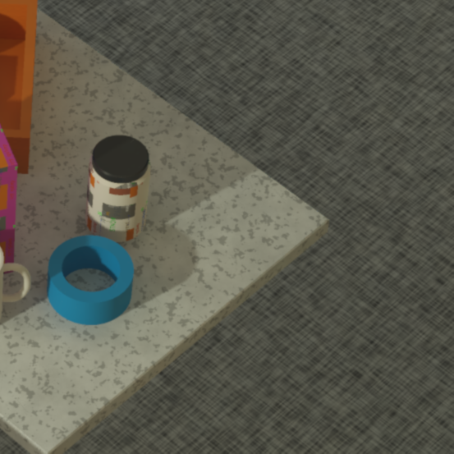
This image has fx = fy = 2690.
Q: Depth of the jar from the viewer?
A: 11.4 feet
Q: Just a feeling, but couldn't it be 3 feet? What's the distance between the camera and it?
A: 11.4 feet
